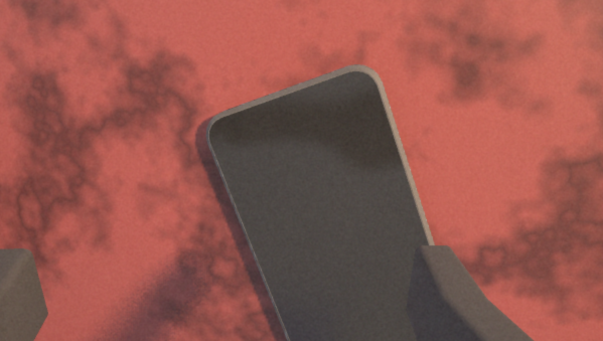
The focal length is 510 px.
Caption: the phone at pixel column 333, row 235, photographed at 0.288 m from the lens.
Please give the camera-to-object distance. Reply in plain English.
The stated value is 0.288 m.
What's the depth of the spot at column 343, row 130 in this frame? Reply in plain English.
0.27 m from the camera.
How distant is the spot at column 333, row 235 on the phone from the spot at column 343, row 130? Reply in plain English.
I get 0.061 m.
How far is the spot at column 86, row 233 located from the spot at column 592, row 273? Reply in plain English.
It comes to 0.301 m.
